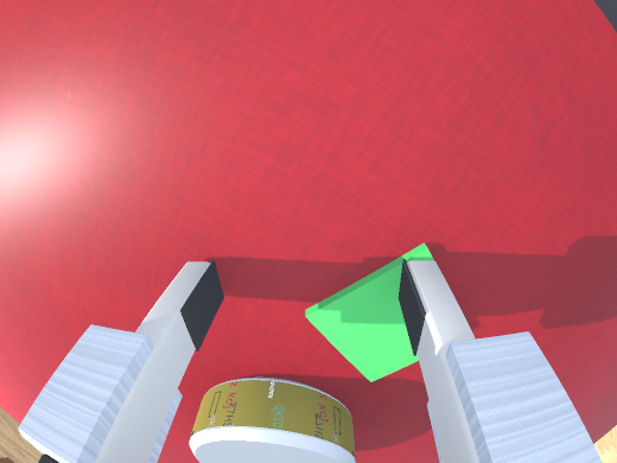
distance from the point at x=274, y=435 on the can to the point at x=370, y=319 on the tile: 61 mm
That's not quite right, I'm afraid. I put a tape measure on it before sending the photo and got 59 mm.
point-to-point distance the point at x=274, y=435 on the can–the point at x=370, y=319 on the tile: 59 mm
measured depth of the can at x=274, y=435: 93 mm
